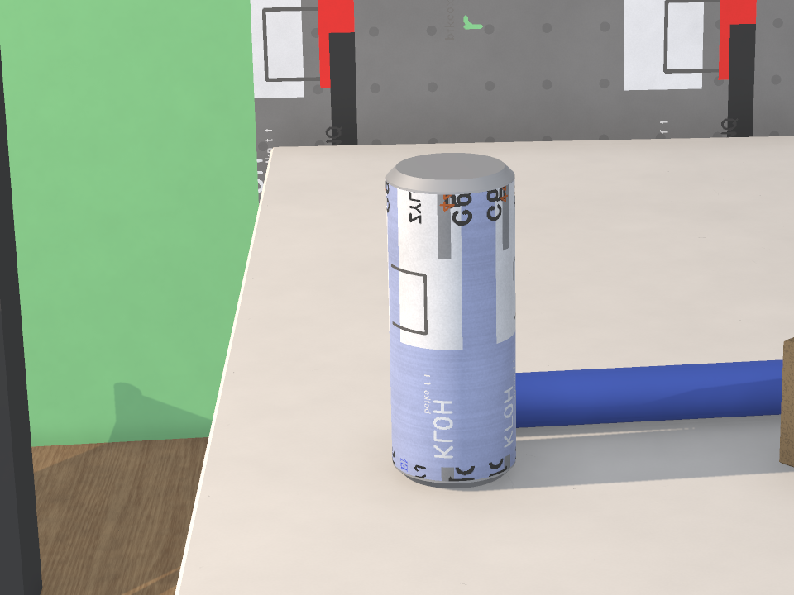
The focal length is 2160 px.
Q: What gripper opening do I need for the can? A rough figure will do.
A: 5 centimeters.
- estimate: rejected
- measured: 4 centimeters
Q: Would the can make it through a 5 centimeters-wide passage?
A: Yes.
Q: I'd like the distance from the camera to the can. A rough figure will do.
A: 67 centimeters.
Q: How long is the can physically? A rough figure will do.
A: 11 centimeters.
